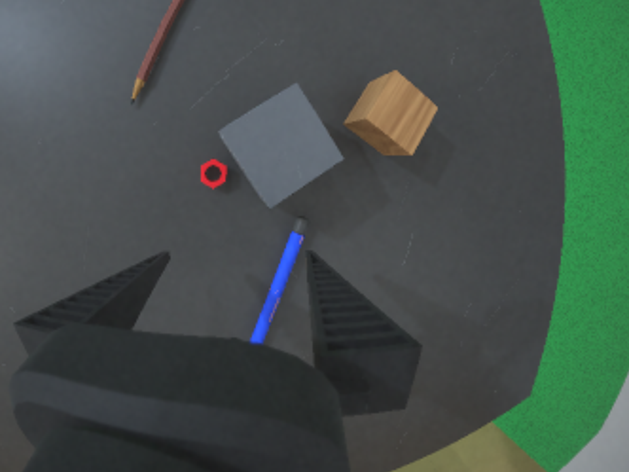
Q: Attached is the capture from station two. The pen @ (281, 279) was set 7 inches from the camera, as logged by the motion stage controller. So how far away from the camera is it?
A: 7 inches
